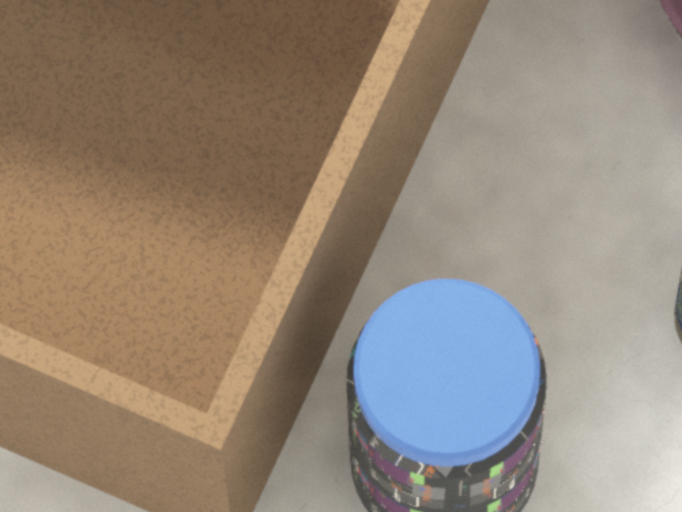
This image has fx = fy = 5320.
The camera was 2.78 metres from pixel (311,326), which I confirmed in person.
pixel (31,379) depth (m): 2.68
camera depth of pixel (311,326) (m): 2.78
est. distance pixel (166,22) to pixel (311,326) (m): 0.24
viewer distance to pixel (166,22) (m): 2.94
